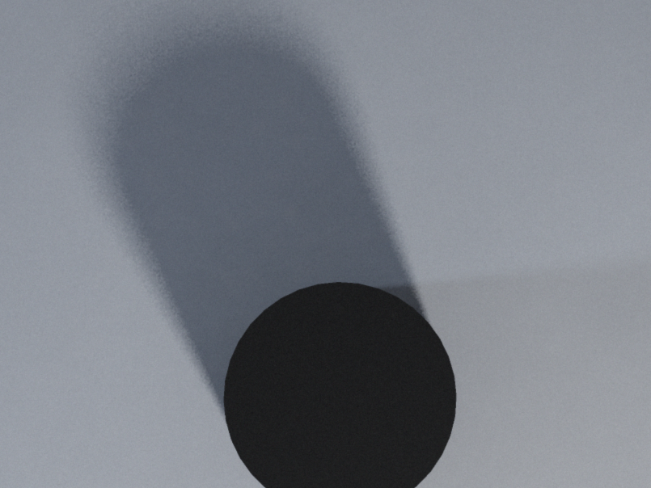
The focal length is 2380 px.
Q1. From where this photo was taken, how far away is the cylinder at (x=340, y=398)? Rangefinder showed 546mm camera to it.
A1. 546mm

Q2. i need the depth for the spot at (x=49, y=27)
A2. approx. 589mm

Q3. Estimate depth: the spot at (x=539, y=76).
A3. approx. 586mm

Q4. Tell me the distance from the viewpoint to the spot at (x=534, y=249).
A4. approx. 582mm

